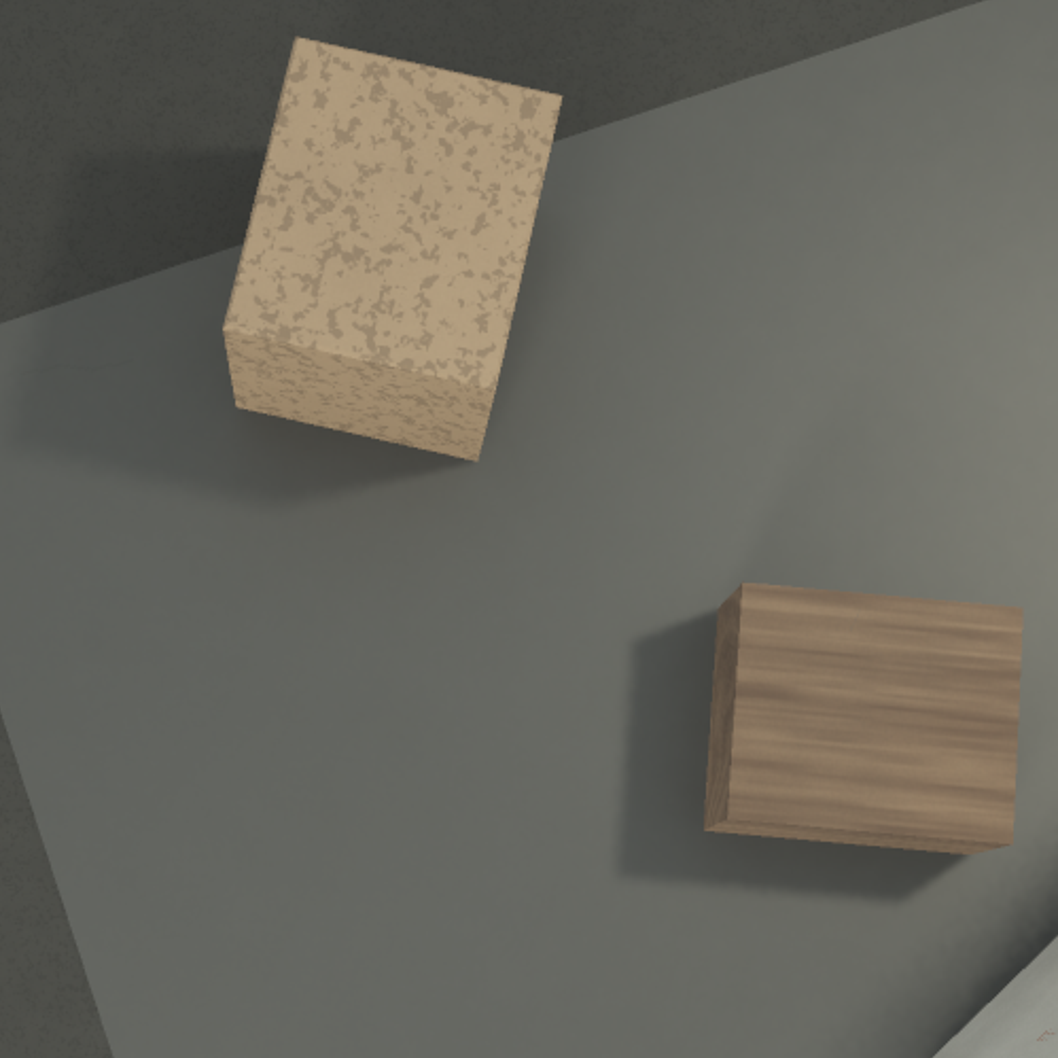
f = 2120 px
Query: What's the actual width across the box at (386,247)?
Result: 0.058 m
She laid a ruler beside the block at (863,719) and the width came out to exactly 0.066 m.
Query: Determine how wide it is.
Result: 0.066 m
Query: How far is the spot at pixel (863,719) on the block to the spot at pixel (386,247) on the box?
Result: 0.147 m
